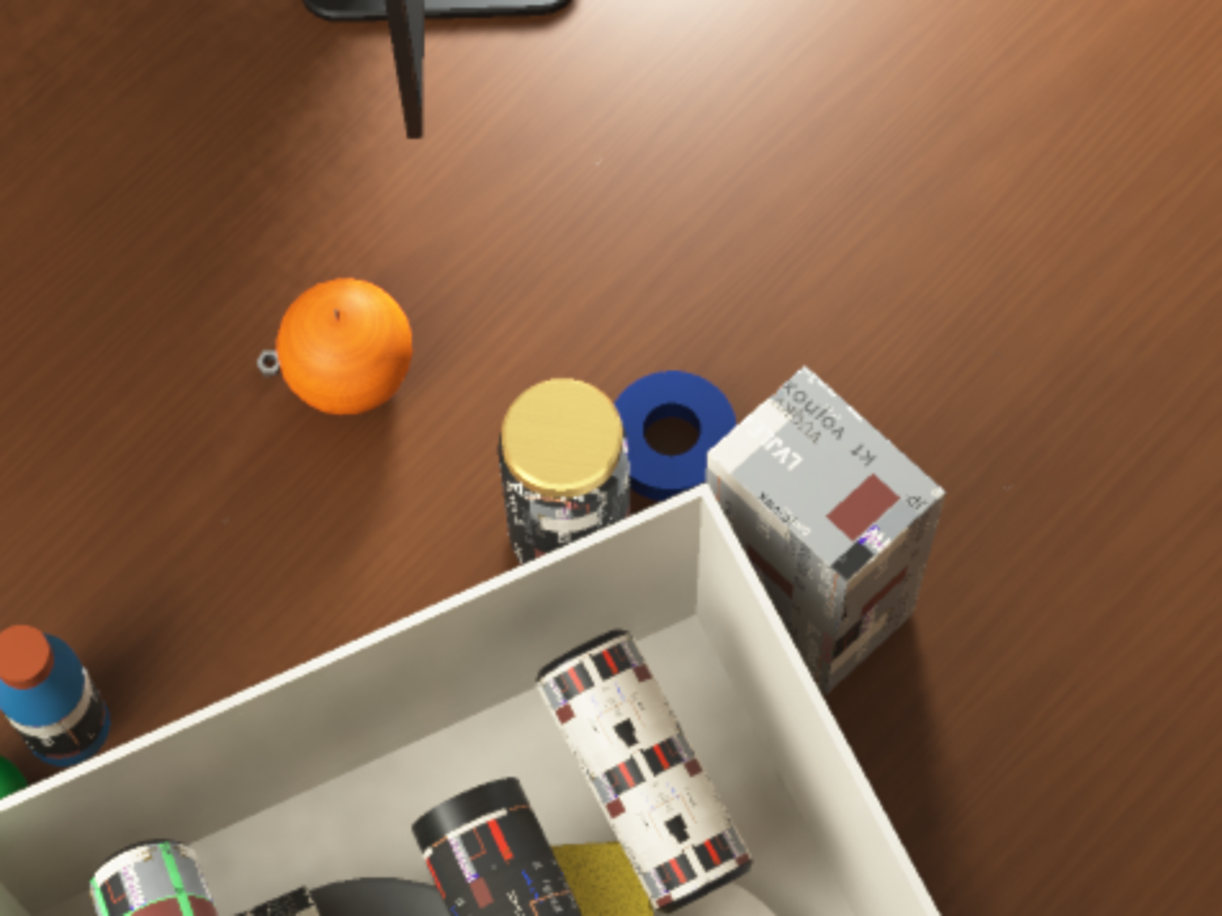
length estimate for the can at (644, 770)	13 centimetres
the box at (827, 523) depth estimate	127 centimetres
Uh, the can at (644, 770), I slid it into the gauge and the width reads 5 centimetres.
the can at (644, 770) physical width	5 centimetres
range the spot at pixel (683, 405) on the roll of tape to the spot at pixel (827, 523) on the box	20 centimetres
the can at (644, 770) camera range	122 centimetres
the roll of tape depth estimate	140 centimetres
